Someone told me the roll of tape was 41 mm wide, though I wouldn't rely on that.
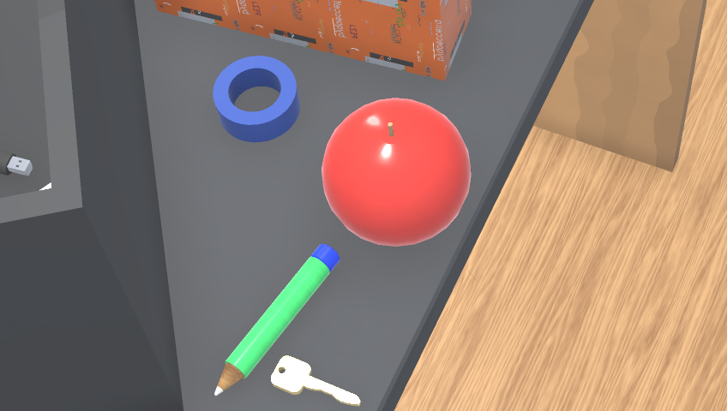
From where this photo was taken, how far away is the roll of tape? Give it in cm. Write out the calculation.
Actual span ≈ 4.9 cm
Edge pixels: (216, 108), (296, 90)
Span in the image = sqrt((296 - 216)^2 + (108 - 90)^2) = 82 px
Focal length ≈ 1470 px
Distance = focal length * actual span / span in the image = 1470 * 4.9 / 82 = 87.8 cm
